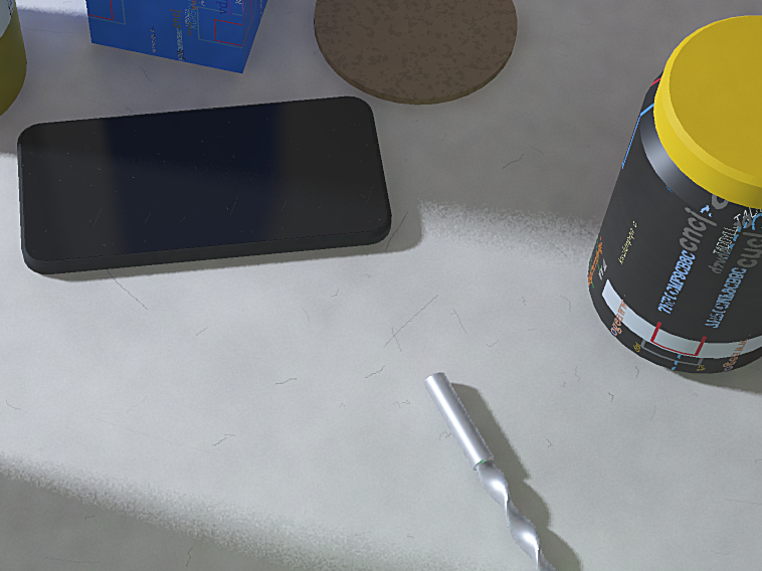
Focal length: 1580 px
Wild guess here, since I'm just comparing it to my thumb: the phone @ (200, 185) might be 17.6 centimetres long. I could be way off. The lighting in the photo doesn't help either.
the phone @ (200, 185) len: 14.3 centimetres.
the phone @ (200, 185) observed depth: 61.9 centimetres.
